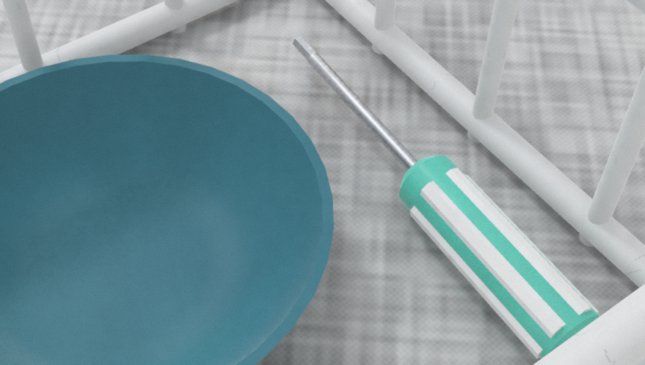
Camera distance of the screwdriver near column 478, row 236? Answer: 26.7 cm
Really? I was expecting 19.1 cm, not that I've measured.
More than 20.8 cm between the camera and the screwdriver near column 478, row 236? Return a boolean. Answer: true
